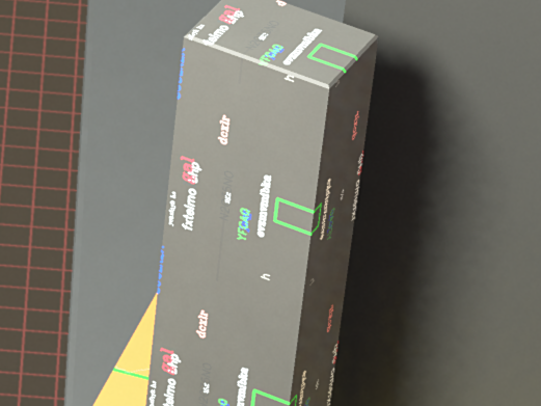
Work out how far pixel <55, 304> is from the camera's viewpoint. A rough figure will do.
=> About 10 feet
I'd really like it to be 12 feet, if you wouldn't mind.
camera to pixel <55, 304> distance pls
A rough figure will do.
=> About 10 feet
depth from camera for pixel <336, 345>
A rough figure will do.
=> About 5 feet
